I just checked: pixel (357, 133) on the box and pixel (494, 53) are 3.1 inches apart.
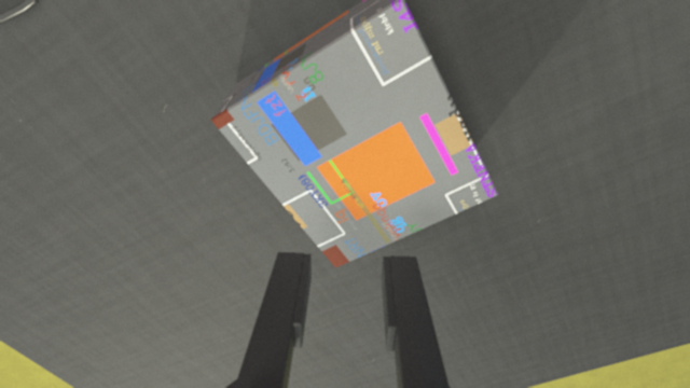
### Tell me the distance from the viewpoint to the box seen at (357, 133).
It's 6.3 inches away.

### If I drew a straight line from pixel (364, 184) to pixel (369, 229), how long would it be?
Straight line: 0.9 inches.

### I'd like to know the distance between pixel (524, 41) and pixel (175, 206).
Straight line: 7.8 inches.

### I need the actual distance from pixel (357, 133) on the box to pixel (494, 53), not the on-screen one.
Straight line: 3.1 inches.

